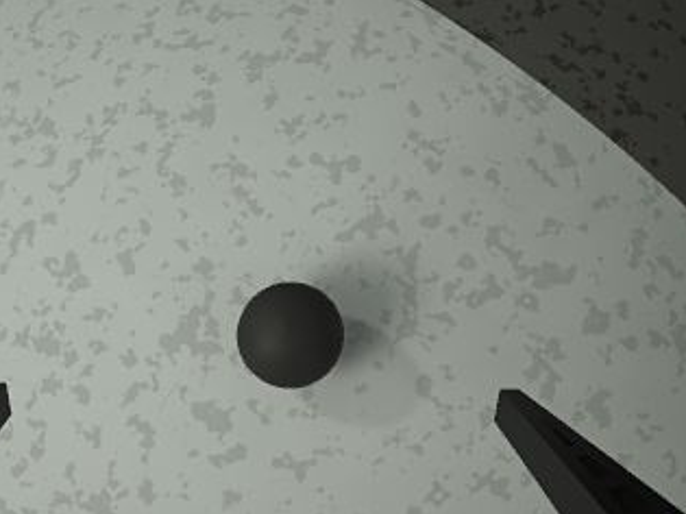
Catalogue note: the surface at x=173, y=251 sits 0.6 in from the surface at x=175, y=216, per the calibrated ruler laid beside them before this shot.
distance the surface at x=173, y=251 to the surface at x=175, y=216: 0.6 in
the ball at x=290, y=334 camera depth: 6.9 in
